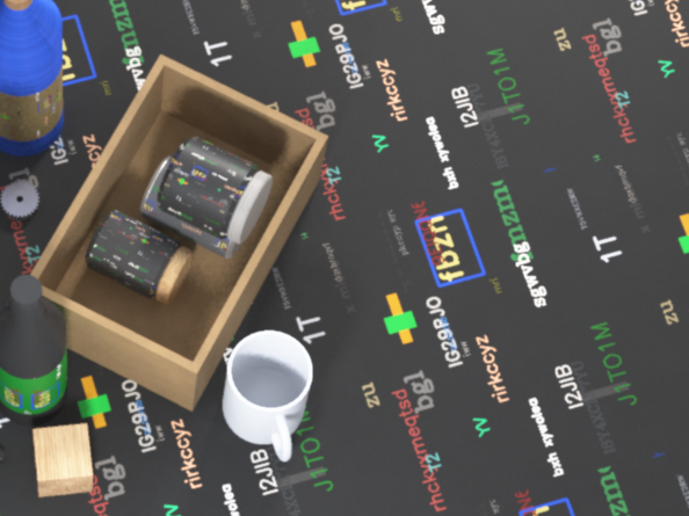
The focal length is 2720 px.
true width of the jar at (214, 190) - 11 cm
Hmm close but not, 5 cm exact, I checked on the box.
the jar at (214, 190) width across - 5 cm
